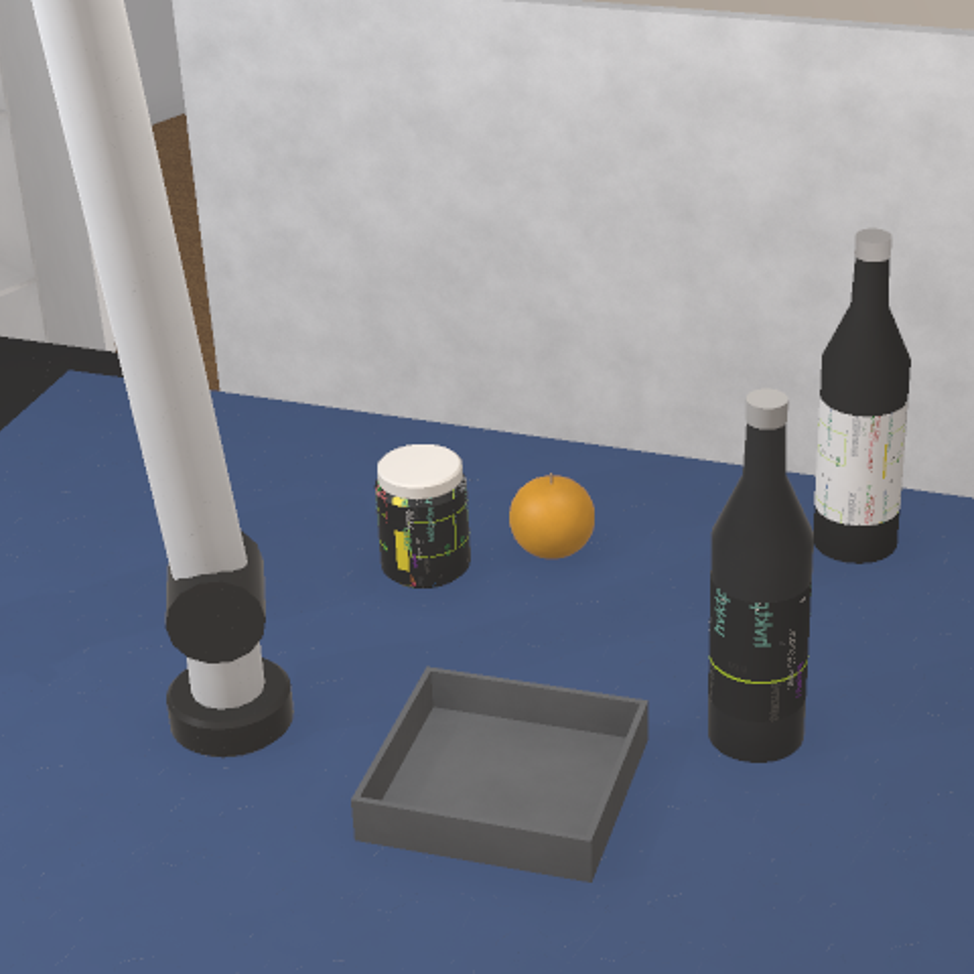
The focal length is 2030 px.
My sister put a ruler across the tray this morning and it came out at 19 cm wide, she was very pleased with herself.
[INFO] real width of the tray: 19 cm.
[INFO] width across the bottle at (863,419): 8 cm.
